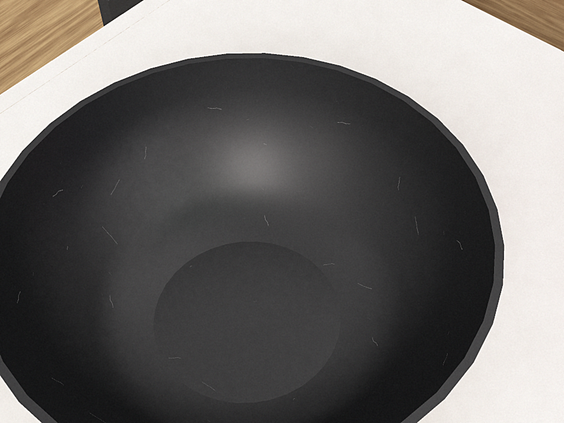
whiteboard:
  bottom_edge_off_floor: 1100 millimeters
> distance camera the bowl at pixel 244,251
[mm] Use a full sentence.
The range from the camera to the bowl at pixel 244,251 is 359 millimeters.
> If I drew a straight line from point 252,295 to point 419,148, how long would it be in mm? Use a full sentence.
The segment joining point 252,295 and point 419,148 has a length of 85 millimeters.
